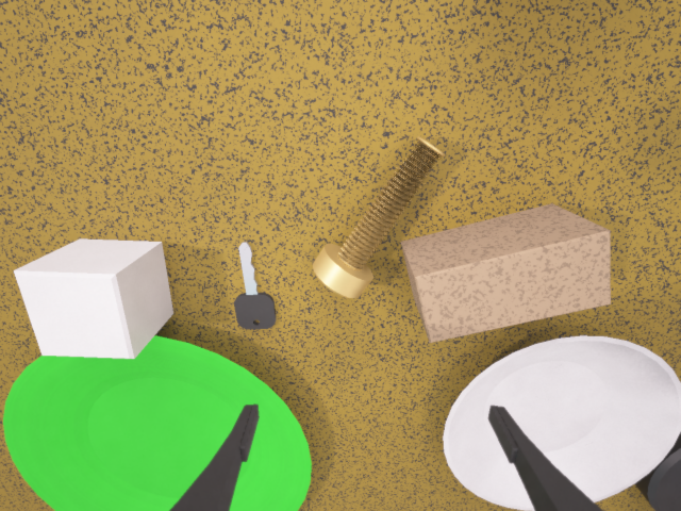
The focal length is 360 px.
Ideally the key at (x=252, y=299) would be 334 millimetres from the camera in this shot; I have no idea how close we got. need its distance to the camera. Around 213 millimetres.
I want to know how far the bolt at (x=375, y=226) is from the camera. Around 175 millimetres.
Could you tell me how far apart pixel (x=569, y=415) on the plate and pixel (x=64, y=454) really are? Around 346 millimetres.
